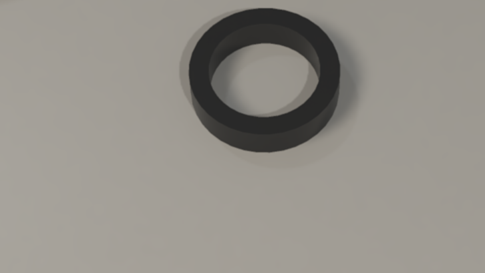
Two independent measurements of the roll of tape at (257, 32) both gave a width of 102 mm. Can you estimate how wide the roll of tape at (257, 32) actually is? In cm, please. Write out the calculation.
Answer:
Real size = 10.2 cm, as given
So the width is 10.2 cm.
